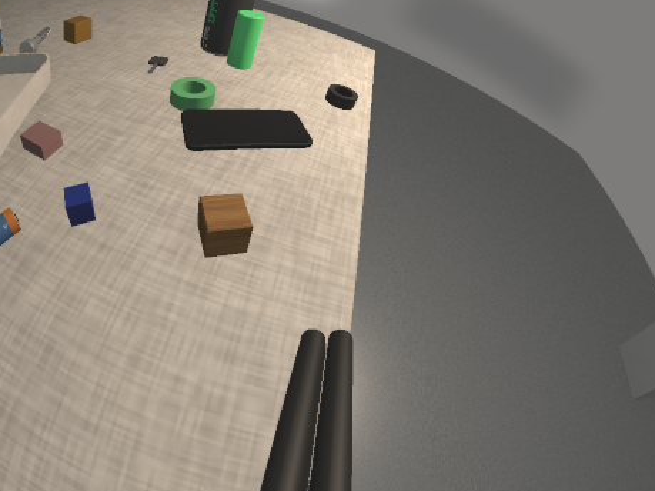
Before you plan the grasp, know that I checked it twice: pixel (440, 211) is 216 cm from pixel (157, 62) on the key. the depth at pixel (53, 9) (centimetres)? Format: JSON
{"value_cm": 55.5}
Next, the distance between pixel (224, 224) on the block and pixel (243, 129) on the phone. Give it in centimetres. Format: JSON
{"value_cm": 21.6}
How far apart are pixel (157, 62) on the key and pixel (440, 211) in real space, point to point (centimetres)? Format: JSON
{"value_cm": 216}
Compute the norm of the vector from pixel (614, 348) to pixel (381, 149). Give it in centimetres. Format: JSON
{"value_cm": 276.5}
